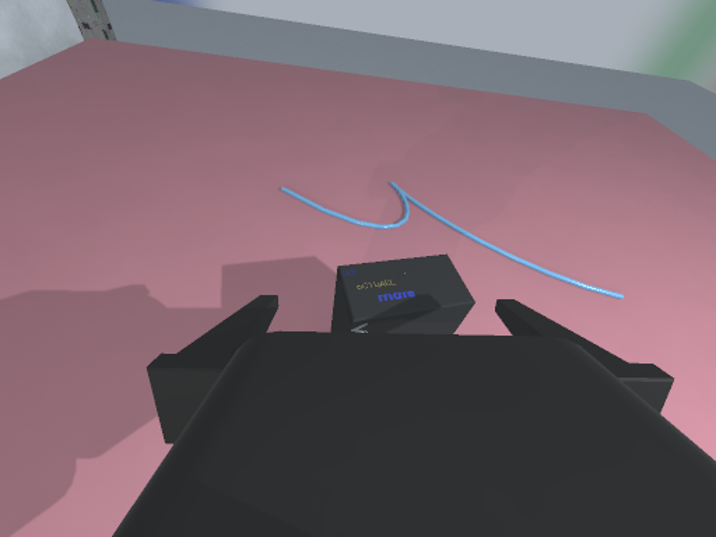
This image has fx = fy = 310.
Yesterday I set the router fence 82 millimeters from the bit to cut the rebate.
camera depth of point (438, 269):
158 millimeters.
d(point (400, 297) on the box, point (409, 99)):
499 millimeters.
